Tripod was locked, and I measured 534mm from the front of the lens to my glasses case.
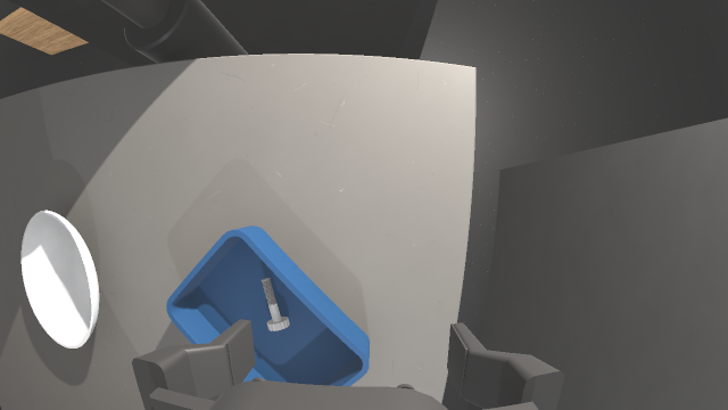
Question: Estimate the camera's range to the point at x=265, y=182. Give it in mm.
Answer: 275

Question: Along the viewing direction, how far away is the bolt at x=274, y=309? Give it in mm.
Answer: 260

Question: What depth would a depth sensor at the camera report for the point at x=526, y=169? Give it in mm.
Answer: 859

